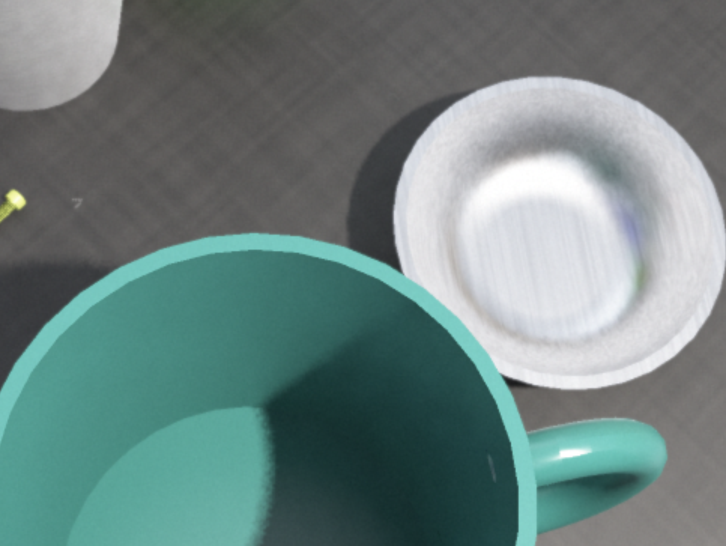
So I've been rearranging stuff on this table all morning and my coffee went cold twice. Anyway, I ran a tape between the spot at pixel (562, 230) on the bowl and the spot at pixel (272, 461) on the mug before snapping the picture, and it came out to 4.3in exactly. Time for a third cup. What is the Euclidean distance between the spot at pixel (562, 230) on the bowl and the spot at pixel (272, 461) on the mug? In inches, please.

According to the information above, 4.3in.

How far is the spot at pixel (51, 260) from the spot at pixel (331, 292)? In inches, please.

Straight line: 5.2in.

